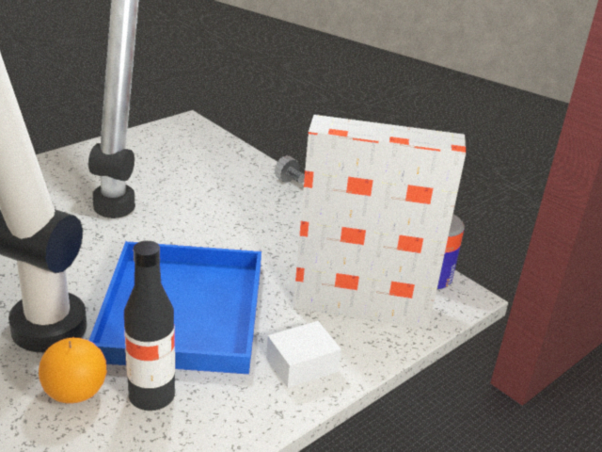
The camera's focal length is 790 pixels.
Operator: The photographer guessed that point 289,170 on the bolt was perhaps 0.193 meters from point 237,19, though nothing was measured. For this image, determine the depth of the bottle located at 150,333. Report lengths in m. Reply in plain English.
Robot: Roughly 0.935 meters.
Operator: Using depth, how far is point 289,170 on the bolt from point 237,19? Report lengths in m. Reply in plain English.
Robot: They're about 3.423 meters apart.
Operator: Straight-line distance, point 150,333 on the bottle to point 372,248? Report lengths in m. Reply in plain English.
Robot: About 0.349 meters, straight-line.
